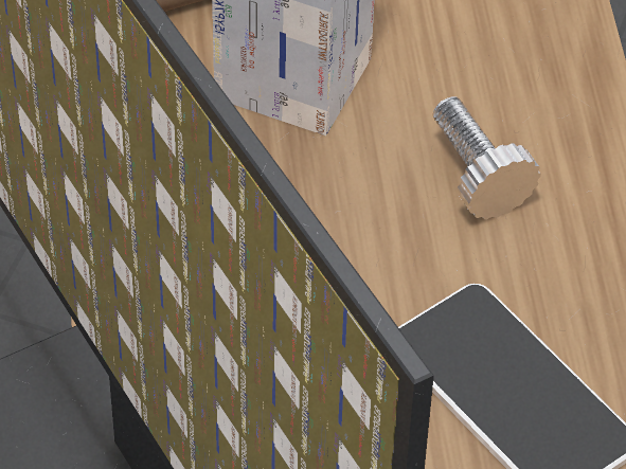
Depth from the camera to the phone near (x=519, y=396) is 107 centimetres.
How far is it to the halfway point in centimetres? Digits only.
53.5
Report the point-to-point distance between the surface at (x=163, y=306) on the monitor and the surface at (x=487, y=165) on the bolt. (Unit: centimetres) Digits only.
29.8
